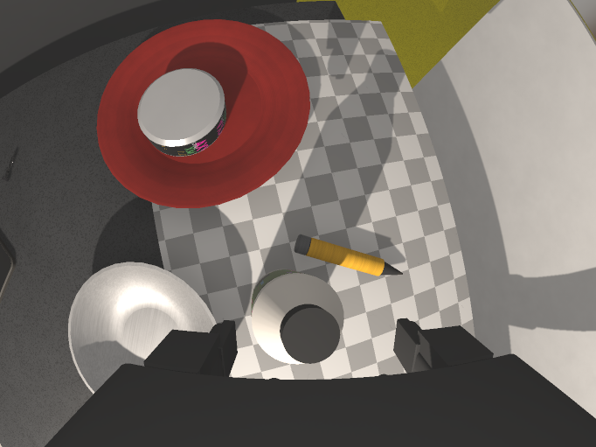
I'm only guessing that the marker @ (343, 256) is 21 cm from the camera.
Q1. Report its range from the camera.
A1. 27 cm

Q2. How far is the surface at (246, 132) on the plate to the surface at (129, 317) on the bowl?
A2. 22 cm

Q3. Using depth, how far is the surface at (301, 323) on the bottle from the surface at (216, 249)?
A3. 15 cm

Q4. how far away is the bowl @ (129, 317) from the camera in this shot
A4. 24 cm

